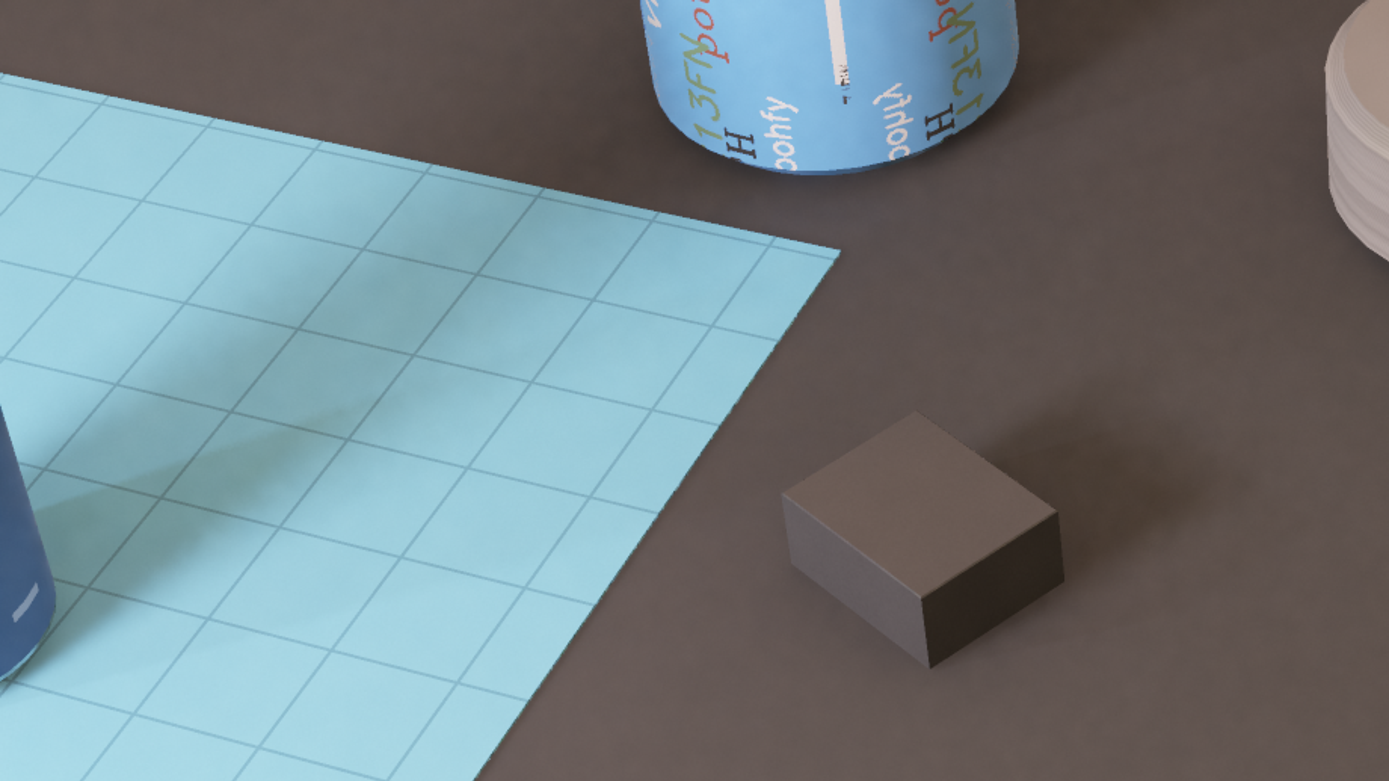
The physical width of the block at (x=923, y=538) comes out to 0.048 m.
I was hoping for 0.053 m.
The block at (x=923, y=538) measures 0.048 m across.
